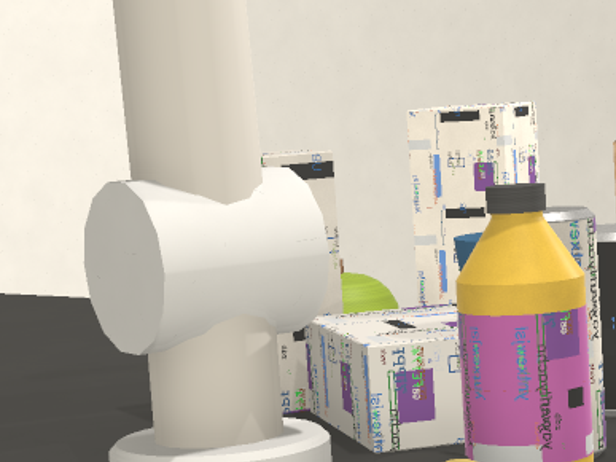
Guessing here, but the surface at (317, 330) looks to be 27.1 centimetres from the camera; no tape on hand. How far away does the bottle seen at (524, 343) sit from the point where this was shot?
The depth is 96.3 centimetres.

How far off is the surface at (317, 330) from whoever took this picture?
121.8 centimetres, roughly.

